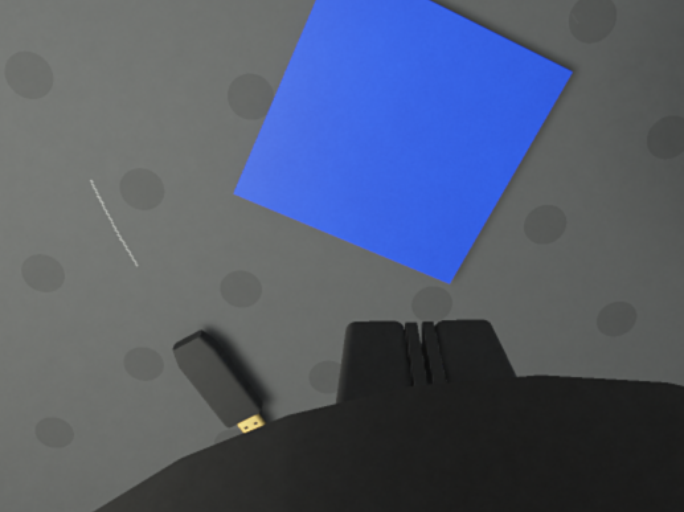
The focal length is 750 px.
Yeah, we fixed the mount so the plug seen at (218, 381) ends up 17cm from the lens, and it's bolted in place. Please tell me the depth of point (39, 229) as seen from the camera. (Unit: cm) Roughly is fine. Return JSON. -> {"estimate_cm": 16}
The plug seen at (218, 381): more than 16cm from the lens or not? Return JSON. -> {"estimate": true}
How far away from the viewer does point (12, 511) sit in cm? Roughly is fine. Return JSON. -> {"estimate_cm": 19}
